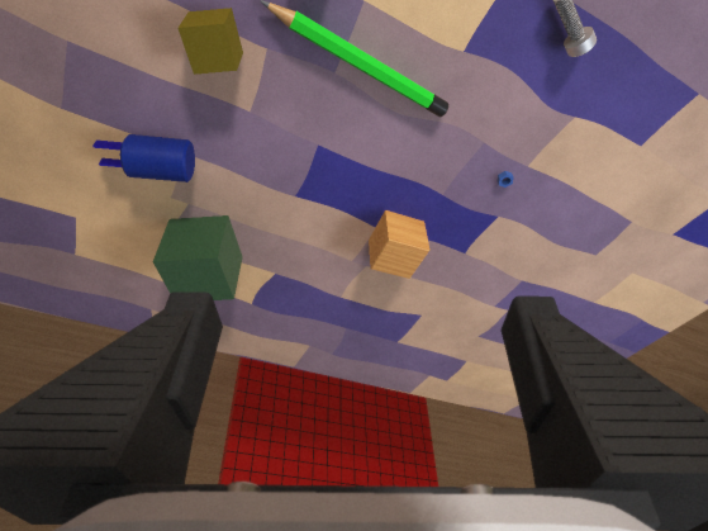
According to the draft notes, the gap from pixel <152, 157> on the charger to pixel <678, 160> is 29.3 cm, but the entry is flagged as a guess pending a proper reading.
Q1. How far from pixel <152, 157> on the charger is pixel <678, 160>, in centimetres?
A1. 34.7 cm

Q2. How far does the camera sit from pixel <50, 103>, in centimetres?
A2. 27.2 cm

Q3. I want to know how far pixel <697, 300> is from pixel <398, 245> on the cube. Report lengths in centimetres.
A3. 31.8 cm

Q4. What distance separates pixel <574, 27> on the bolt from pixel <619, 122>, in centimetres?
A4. 8.3 cm

